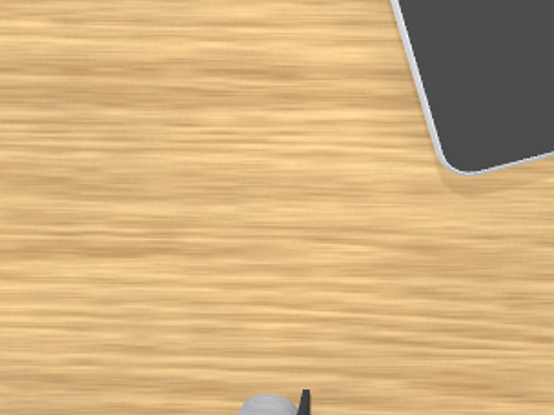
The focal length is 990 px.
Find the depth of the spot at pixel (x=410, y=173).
about 11.2 inches
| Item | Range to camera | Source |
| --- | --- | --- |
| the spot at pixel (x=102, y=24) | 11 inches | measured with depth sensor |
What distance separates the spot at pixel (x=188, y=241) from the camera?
about 12 inches
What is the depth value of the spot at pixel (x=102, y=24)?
11 inches
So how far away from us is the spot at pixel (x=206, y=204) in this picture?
about 11.7 inches
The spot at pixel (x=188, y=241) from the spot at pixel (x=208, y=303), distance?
about 0.9 inches
